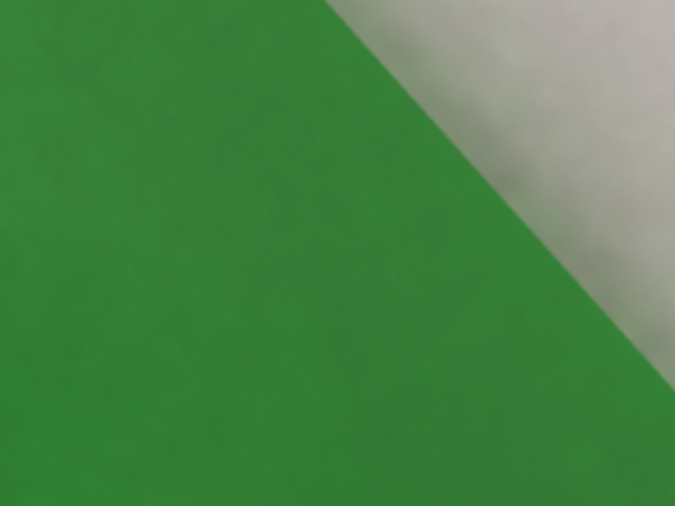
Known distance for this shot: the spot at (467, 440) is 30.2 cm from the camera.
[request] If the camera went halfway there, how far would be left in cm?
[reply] 15.1 cm.
